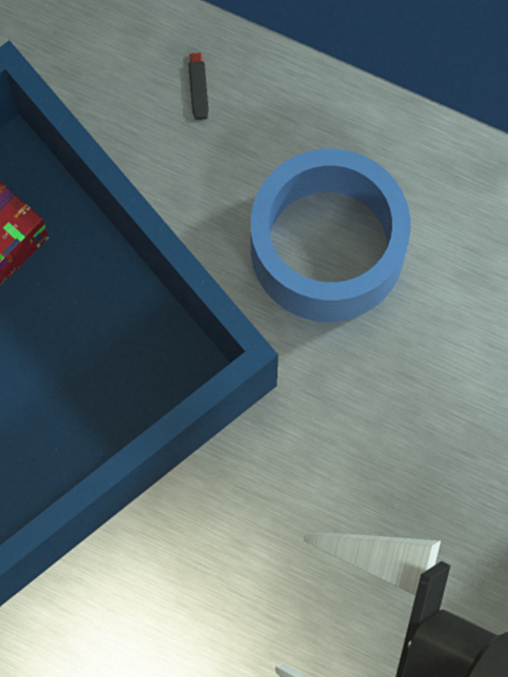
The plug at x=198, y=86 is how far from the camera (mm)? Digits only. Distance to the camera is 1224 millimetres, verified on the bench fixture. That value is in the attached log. 1224
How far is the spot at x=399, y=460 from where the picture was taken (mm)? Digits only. 1163
